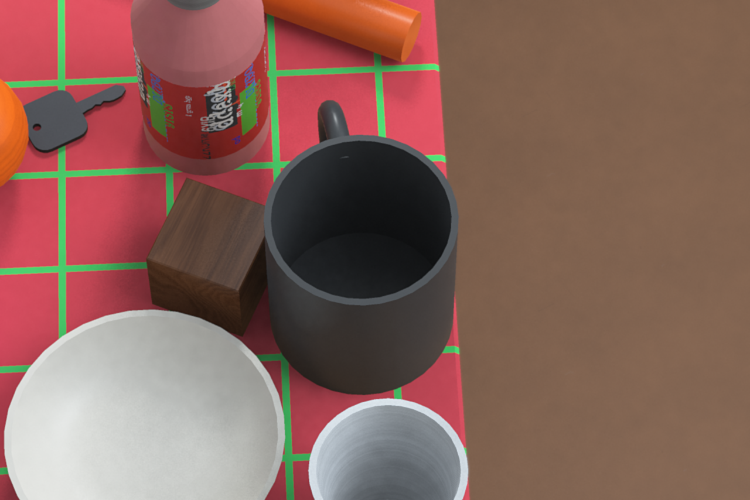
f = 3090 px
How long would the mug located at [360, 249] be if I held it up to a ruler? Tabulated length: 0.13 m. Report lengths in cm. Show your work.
True span = 13.0 cm (given)
There's nothing to calculate: the length is 13.0 cm.
